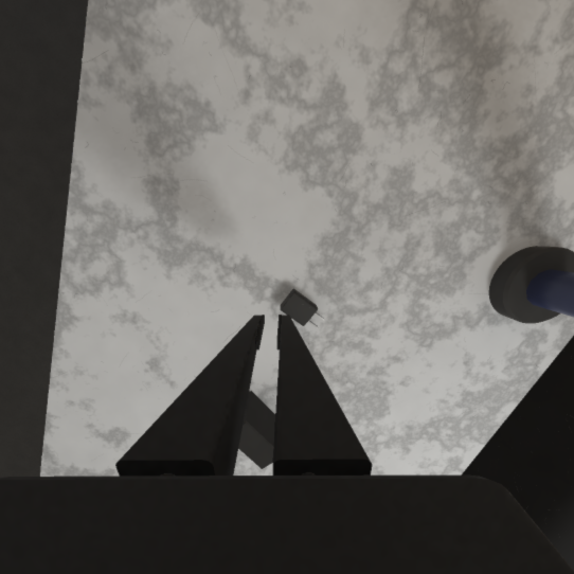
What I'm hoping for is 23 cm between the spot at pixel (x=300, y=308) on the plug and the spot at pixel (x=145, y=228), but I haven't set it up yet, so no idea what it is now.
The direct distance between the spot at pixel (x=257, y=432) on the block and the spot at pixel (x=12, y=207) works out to 134.9 cm.
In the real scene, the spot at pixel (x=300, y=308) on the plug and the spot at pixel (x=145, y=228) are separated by 19.1 cm, point to point.
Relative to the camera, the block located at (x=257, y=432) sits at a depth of 24.5 cm.
